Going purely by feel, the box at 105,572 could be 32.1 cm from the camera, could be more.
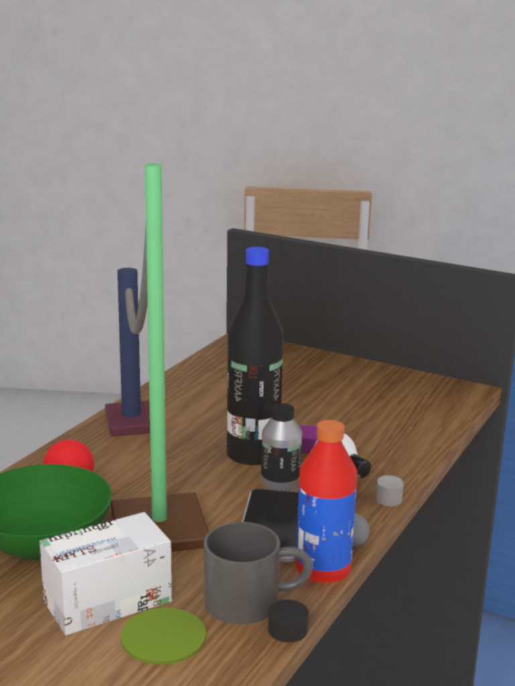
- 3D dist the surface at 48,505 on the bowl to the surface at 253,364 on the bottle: 32.2 cm.
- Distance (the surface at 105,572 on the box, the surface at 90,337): 274.4 cm.
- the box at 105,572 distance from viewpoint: 104.5 cm.
